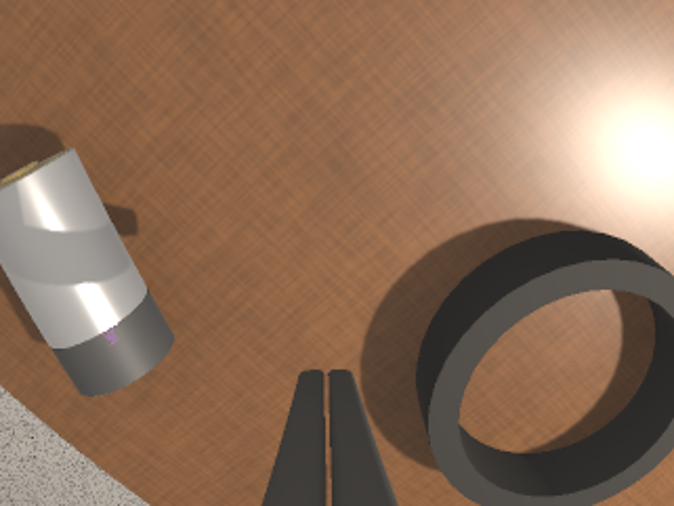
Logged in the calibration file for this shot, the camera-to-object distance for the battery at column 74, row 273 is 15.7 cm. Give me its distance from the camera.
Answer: 15.7 cm.
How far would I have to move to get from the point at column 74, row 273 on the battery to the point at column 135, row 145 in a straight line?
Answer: About 4.1 cm.
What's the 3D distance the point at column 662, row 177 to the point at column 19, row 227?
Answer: About 18.4 cm.
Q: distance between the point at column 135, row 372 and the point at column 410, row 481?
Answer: About 10.9 cm.
